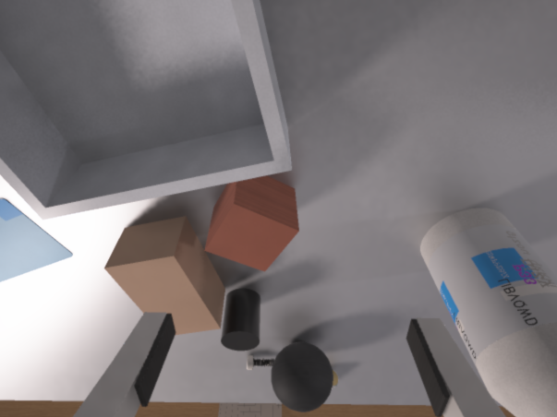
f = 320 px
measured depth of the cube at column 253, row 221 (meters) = 0.151
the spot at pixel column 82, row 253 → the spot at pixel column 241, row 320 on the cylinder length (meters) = 0.115
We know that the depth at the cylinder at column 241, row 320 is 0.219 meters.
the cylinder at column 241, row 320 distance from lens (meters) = 0.219
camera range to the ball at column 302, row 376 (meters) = 0.252
